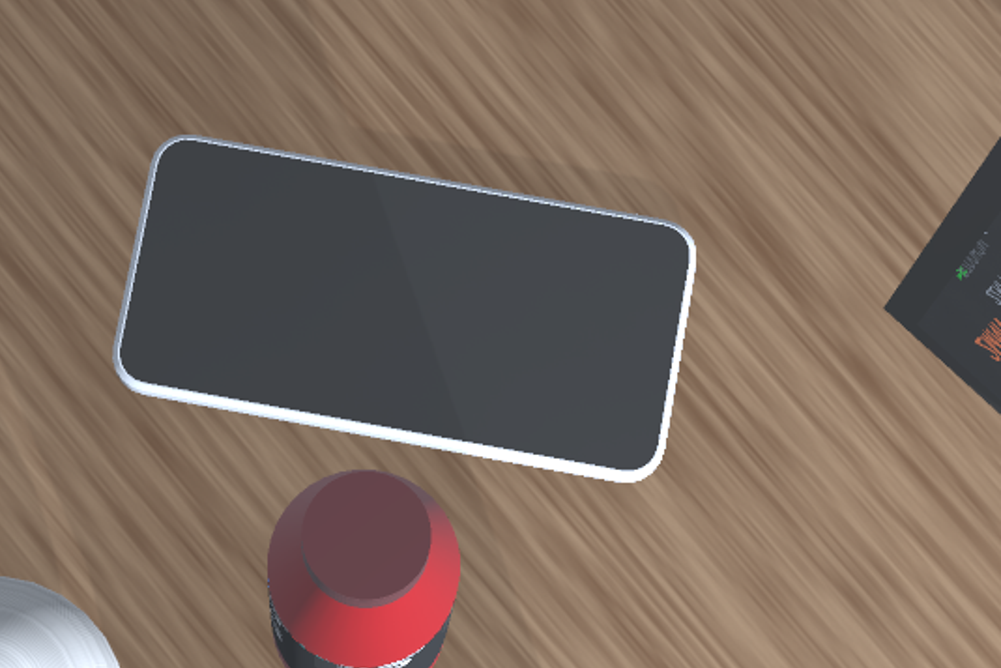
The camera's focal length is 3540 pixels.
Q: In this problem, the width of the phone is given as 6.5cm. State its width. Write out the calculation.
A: Physical size = 6.5 cm, as given
Answer: 6.5 cm
